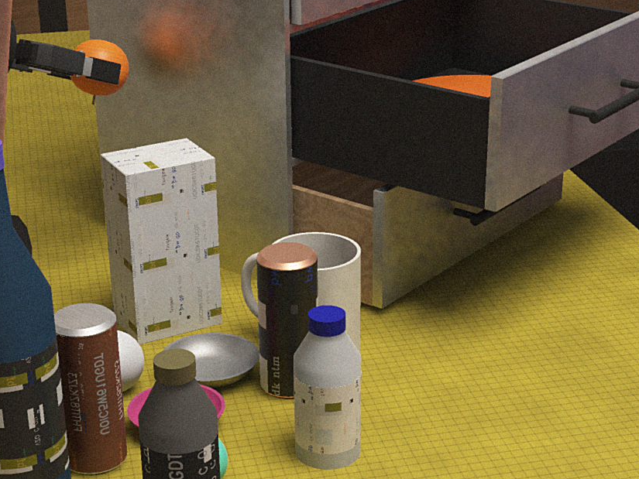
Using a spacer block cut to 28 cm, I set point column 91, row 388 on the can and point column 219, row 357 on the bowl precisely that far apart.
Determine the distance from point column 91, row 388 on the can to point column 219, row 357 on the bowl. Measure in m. 0.28 meters
